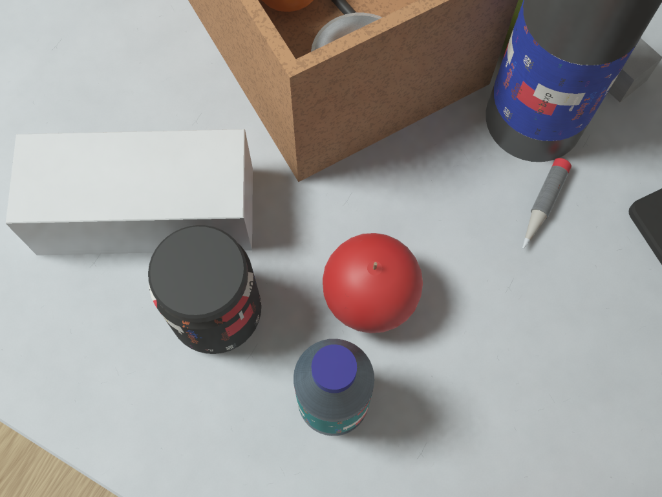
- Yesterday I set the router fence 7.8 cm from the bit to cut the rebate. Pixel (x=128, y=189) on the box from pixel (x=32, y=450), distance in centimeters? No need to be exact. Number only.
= 110
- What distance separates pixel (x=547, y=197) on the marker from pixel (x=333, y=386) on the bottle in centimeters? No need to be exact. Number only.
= 28
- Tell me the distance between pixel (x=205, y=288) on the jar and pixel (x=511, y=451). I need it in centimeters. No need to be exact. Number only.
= 27
